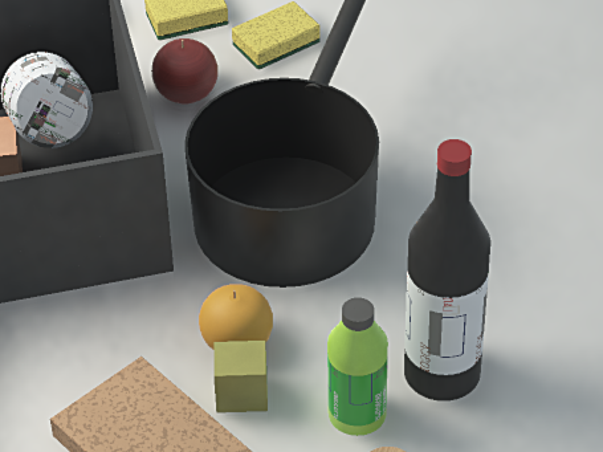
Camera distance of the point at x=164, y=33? 227 cm
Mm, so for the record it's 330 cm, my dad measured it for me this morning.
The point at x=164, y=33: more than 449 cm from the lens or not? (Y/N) N
